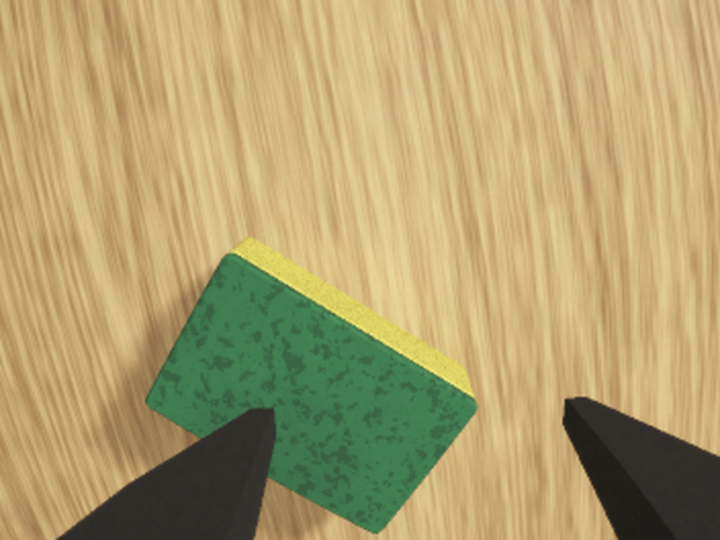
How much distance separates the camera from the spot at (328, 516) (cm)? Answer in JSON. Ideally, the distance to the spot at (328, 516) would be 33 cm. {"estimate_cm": 26}
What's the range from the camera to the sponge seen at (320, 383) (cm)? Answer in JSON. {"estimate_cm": 21}
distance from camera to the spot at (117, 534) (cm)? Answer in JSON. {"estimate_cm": 8}
